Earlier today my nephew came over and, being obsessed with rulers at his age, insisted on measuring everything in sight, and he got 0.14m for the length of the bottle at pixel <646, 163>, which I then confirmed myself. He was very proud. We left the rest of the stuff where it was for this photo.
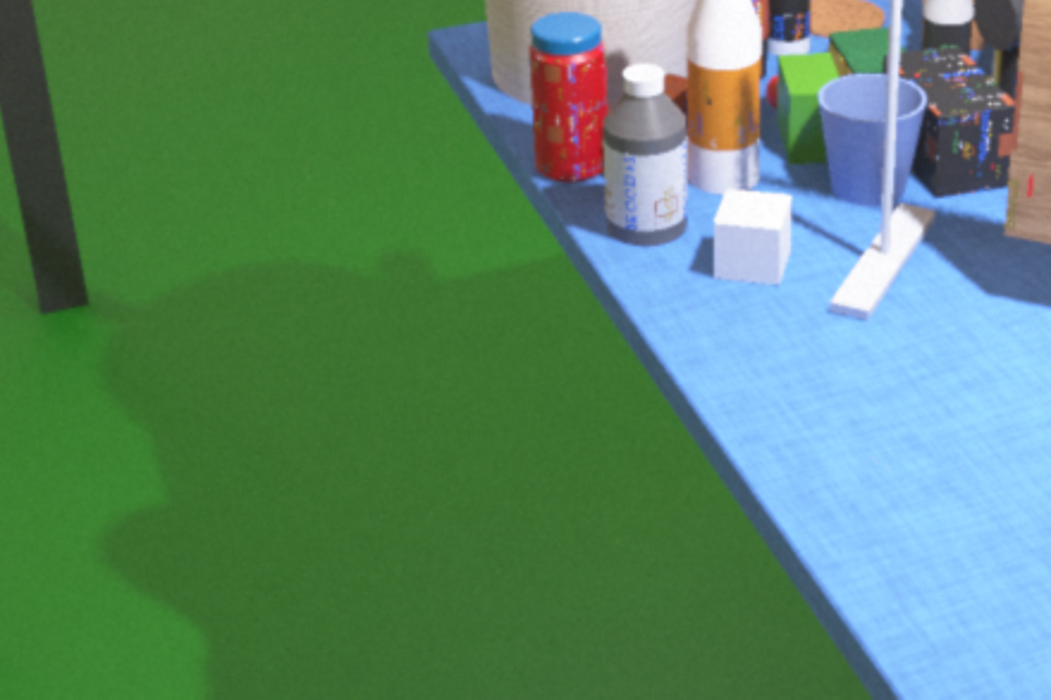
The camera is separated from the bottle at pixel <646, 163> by 1.4m.
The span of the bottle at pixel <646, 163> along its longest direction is 0.14m.
